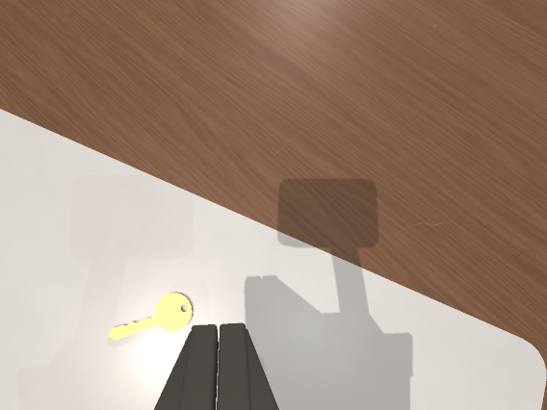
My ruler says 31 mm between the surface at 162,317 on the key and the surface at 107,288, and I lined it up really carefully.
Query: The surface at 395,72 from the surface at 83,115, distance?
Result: About 181 mm.
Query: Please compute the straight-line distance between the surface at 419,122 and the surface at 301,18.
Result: About 94 mm.
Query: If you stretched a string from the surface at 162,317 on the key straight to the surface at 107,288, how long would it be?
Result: 31 mm.
